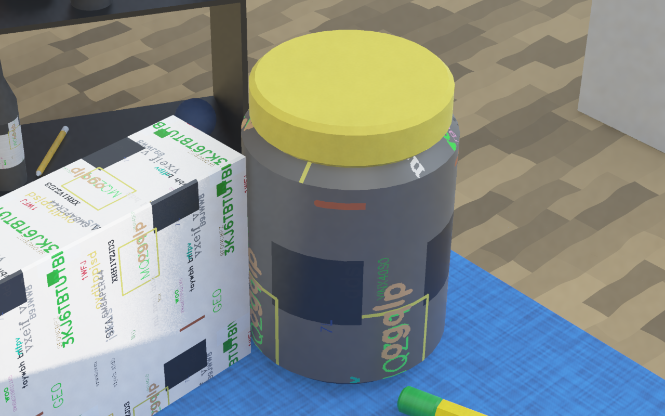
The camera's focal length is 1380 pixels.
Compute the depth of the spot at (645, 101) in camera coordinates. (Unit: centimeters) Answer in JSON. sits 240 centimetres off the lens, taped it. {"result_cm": 240}
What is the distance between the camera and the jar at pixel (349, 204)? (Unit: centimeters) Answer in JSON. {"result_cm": 47.3}
